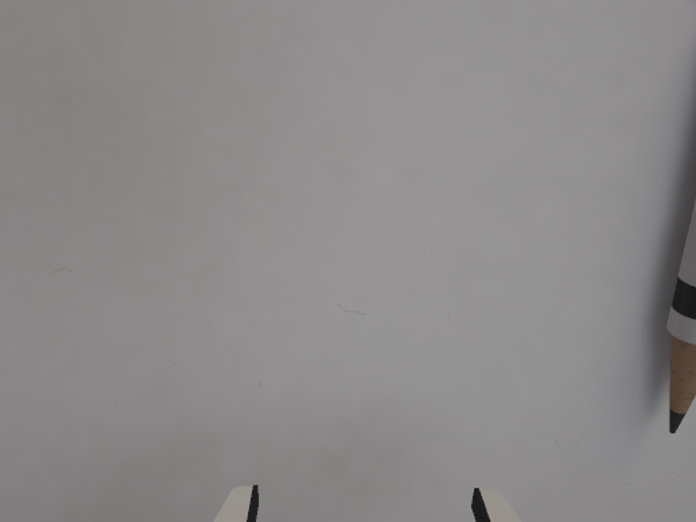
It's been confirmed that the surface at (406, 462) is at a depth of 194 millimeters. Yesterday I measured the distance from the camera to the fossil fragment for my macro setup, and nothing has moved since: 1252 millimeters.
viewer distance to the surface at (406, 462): 194 millimeters
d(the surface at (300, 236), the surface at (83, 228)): 64 millimeters
